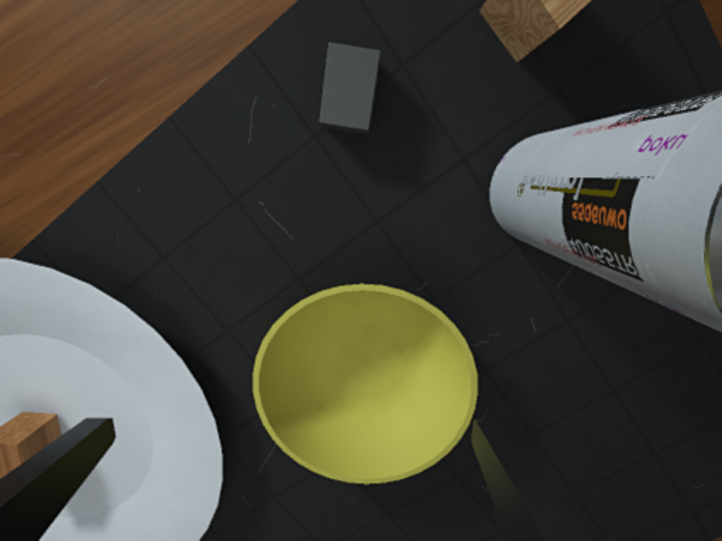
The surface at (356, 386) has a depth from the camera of 0.215 m.
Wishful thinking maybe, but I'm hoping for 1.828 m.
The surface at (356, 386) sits 0.215 m from the camera.
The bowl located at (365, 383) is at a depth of 0.214 m.
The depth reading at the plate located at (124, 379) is 0.219 m.
